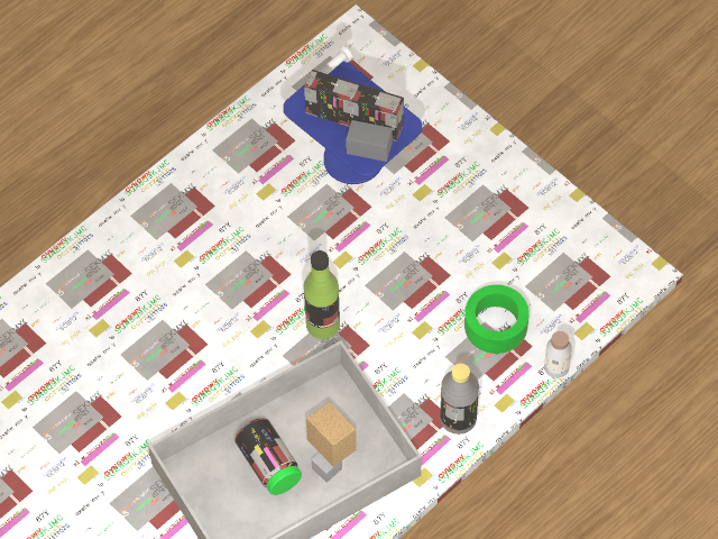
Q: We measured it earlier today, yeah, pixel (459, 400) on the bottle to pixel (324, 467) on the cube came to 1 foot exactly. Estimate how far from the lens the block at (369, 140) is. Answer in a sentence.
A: That's 16.3 feet.
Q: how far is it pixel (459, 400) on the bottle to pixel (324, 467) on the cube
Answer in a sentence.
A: No need to estimate: it's 1 foot.
